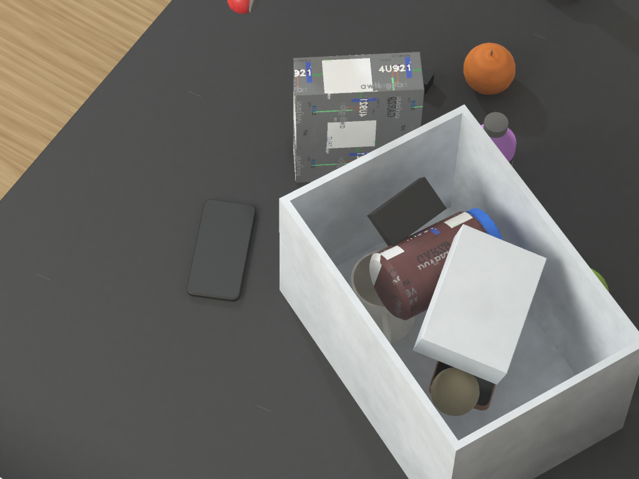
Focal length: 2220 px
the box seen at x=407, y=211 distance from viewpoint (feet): 8.6
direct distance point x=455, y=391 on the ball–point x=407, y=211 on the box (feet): 0.7
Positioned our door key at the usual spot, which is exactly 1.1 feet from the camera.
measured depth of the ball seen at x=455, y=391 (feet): 8.4
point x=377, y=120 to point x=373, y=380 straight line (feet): 1.2
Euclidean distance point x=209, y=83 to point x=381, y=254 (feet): 1.5
